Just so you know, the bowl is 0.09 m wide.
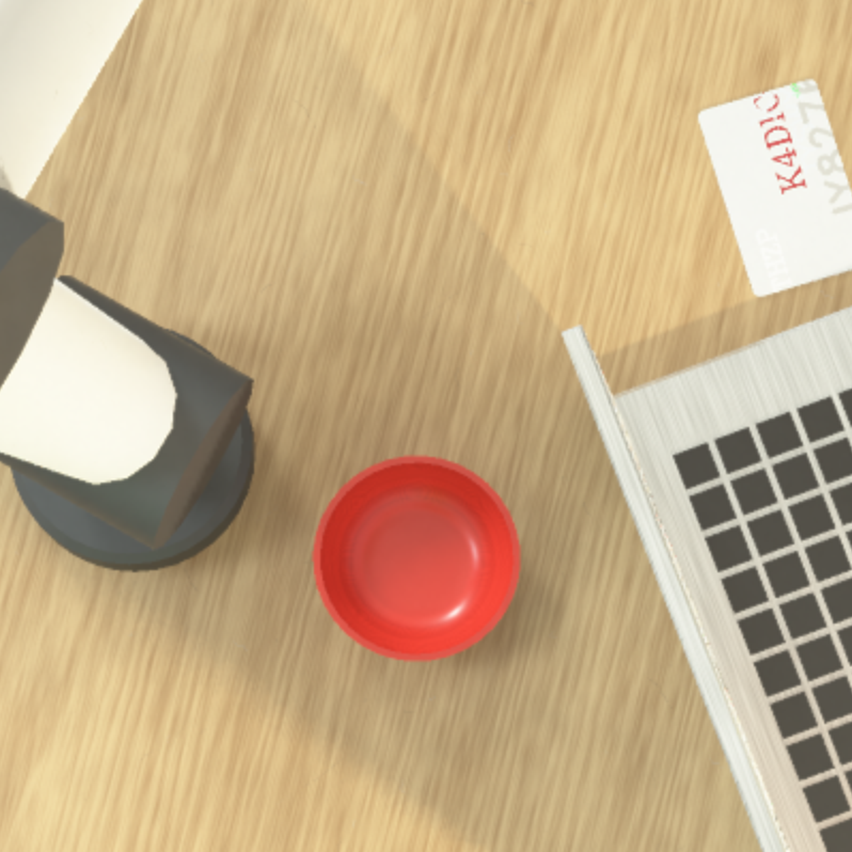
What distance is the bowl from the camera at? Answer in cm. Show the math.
True span ~ 9.0 cm, as given
Endpoints: (314, 558), (519, 558)
Span in pixels = 519 - 314 = 205 px
Focal length ~ 3230 px
Distance from the camera = focal length * true span / span in pixels = 3230 * 9.0 / 205 = 141.8 cm
